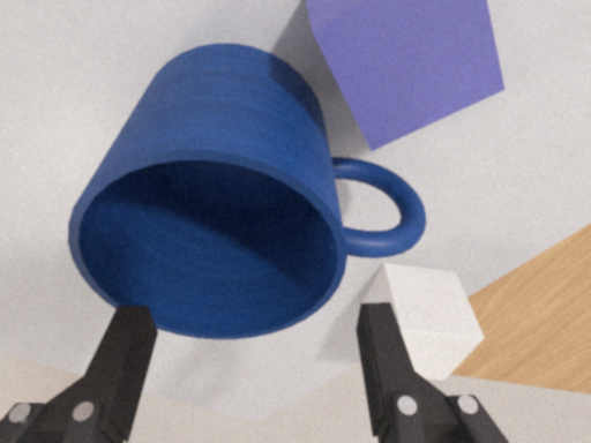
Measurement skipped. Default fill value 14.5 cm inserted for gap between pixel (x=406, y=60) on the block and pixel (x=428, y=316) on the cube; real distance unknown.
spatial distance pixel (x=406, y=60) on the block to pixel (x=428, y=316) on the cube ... 15.1 cm
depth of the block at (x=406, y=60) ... 12 cm
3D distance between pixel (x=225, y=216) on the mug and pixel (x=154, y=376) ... 20.7 cm
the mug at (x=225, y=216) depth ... 20.5 cm
